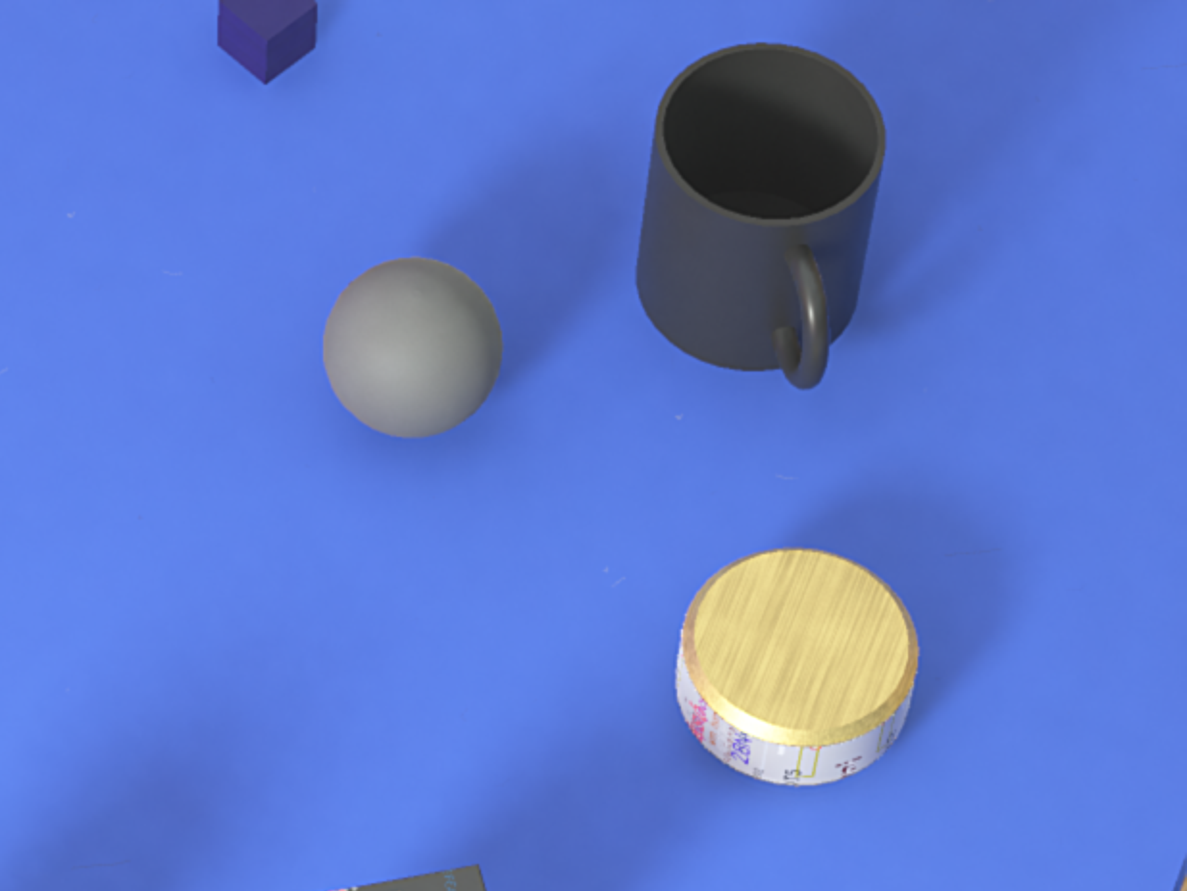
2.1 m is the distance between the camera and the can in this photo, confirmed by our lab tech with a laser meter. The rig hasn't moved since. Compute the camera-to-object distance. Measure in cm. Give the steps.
Distance from the camera = 210.0 cm (from the question)
No estimate is needed, so the answer is 210.0 cm.
